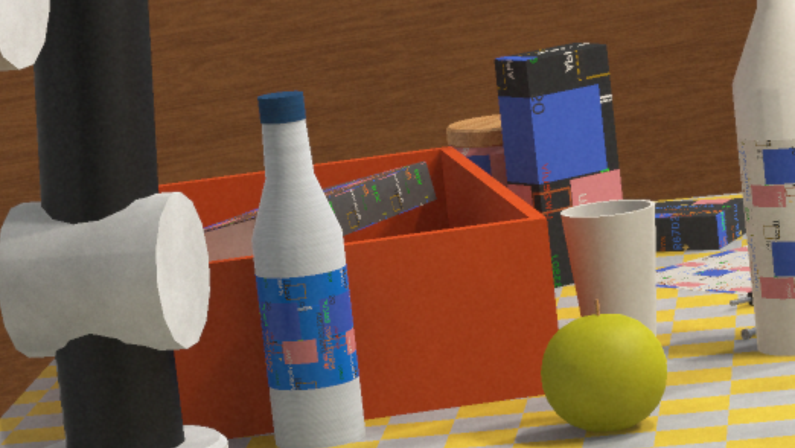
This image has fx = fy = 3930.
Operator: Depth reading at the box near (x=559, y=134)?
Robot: Approx. 10 feet
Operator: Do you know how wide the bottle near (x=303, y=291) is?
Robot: Approx. 0.2 feet
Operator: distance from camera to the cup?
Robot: Approx. 8.8 feet
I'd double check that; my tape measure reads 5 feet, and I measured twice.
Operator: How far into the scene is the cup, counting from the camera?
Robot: 5 feet
